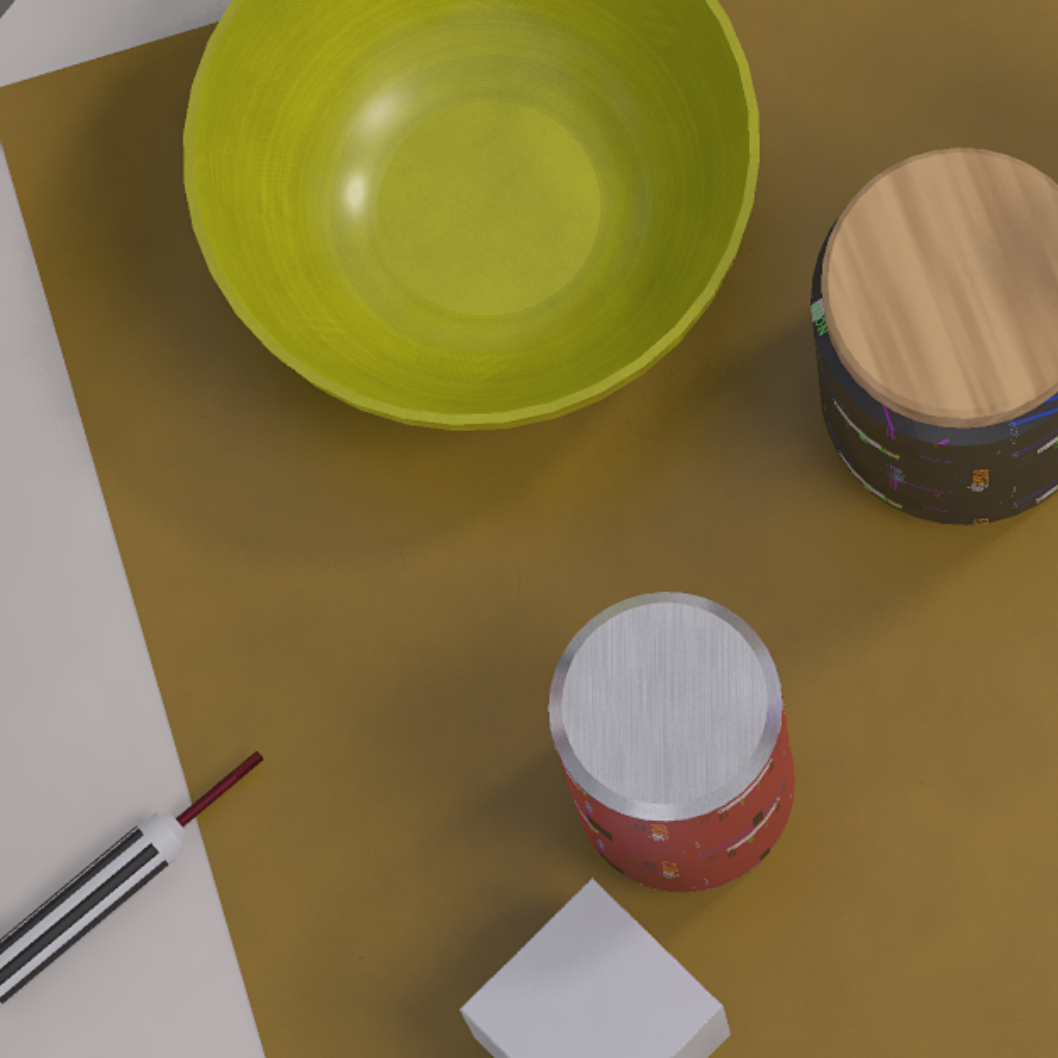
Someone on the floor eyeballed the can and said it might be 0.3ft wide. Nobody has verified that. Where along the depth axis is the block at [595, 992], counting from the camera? About 5.8ft.
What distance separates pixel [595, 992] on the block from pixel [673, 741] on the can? I'd say 0.3ft.
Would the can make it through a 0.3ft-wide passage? Yes.
